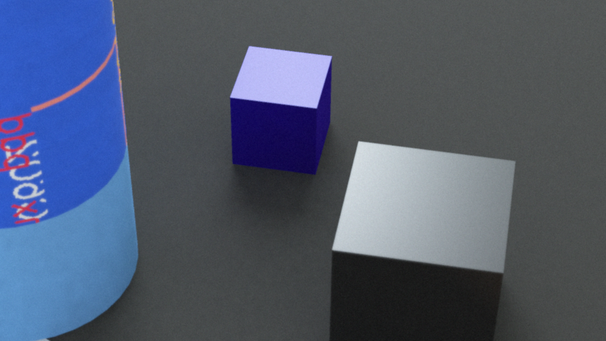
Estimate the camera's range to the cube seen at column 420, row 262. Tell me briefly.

Maybe 31.6 cm.

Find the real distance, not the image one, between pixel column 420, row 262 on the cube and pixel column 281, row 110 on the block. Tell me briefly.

Close to 8.6 cm.

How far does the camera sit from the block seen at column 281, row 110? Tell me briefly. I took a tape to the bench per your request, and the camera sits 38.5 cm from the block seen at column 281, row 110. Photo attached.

You said it's 38.5 cm.

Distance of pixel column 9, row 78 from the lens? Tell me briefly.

It's 29.6 cm away.

